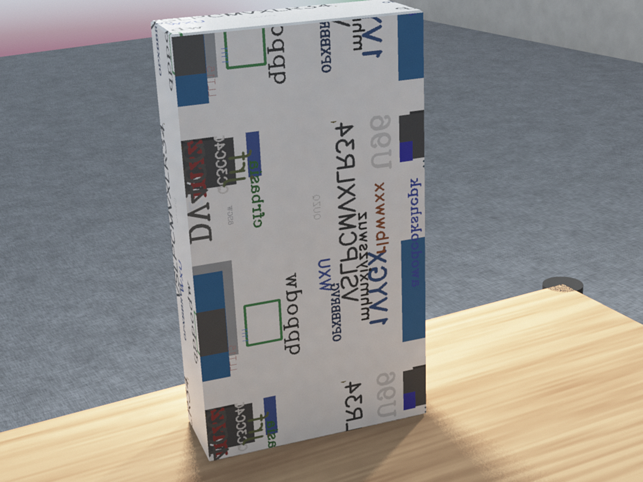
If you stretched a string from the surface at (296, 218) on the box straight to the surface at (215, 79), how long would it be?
60 millimeters
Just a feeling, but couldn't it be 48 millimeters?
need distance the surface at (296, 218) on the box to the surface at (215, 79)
60 millimeters
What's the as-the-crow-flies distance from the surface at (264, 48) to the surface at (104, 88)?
3590 millimeters
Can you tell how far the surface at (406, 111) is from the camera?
394 millimeters
